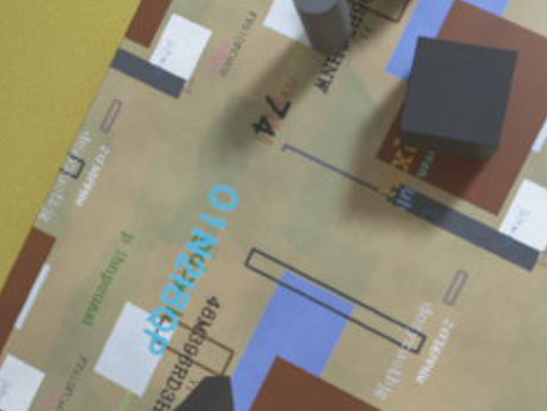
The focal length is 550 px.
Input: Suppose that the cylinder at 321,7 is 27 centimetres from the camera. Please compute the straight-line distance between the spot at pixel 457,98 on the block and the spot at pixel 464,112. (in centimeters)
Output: roughly 0.8 centimetres
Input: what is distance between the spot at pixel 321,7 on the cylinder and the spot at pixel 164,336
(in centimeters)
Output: roughly 19.6 centimetres
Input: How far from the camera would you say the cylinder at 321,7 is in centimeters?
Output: 27 centimetres
